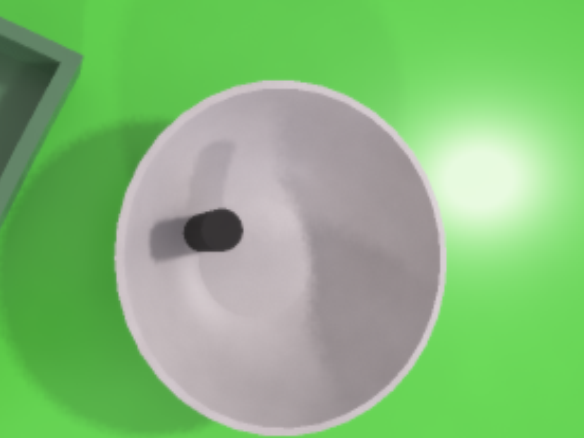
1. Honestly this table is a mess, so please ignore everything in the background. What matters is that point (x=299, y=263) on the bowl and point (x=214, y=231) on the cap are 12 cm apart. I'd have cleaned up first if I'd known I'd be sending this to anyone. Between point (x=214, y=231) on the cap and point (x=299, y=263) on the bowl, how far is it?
12 cm.
